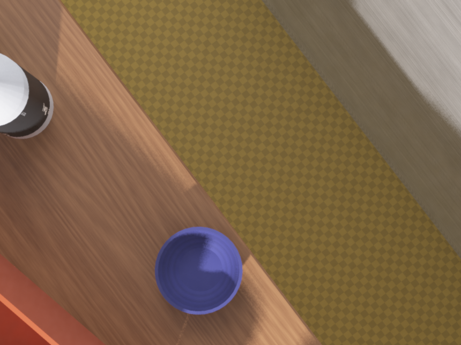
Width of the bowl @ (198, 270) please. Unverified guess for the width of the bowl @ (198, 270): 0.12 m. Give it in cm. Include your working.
Depth ≈ 78.8 cm
Endpoints: (155, 270), (242, 270)
Span in pixels = 242 - 155 = 87 px
Focal length ≈ 830 px
Physical span = depth * span in pixels / focal length = 78.8 * 87 / 830 = 8.3 cm
